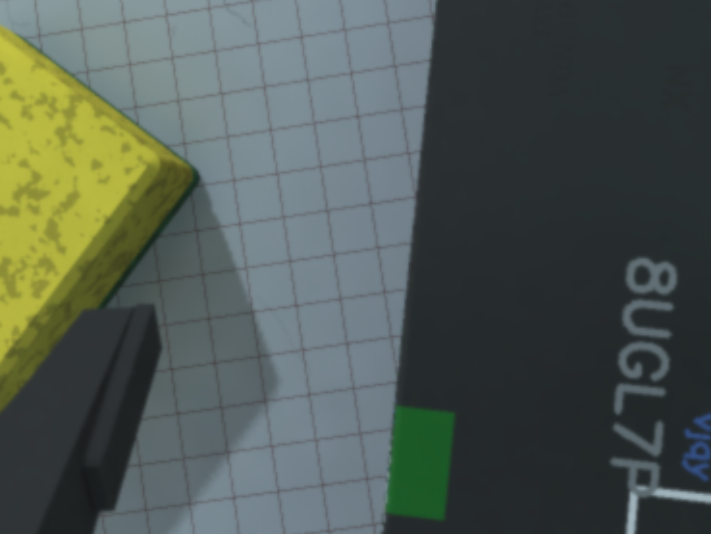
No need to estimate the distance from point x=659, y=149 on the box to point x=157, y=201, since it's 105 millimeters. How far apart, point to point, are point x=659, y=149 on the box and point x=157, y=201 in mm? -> 105 millimeters.
